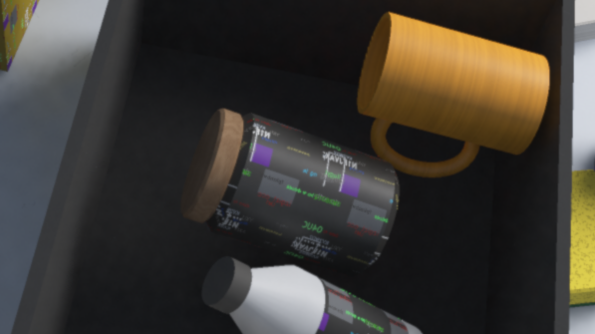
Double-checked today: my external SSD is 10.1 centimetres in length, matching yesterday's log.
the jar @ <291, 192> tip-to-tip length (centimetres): 13.5
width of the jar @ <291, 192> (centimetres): 7.7
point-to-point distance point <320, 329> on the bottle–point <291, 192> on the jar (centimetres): 8.5
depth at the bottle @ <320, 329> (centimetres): 73.6
